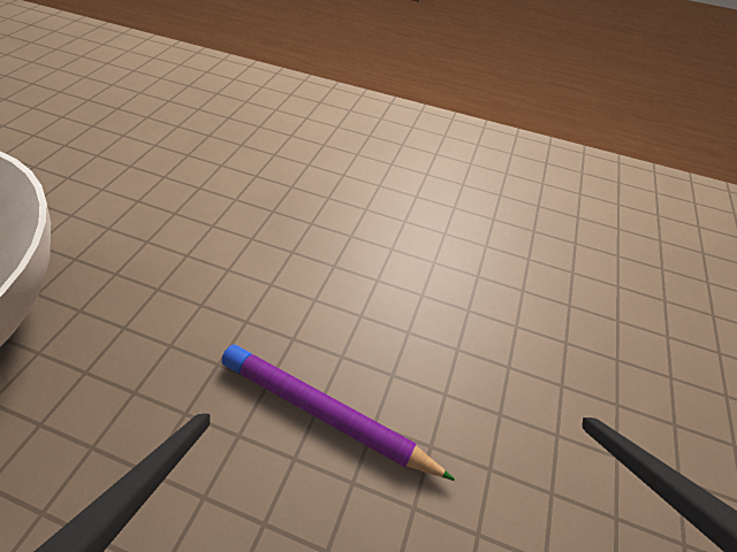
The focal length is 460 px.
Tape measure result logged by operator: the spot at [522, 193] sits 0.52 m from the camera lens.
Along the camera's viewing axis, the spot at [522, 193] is 0.52 m out.
